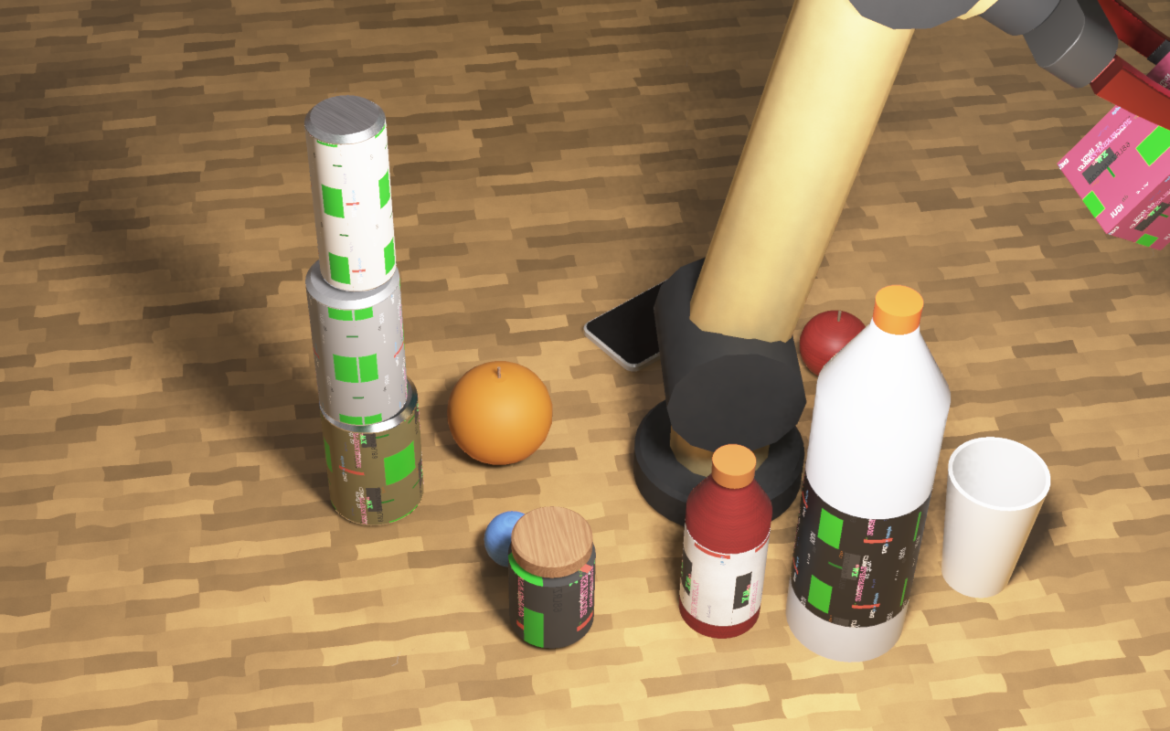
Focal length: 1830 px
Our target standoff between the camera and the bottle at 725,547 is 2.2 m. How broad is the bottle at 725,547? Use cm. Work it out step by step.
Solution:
Depth: about 129.9 cm
Edge pixels: (684, 537), (768, 545)
Apparent size = sqrt((768 - 684)^2 + (545 - 537)^2) = 84 px
Actual size = depth * apparent size / focal length = 129.9 * 84 / 1830 = 6.0 cm
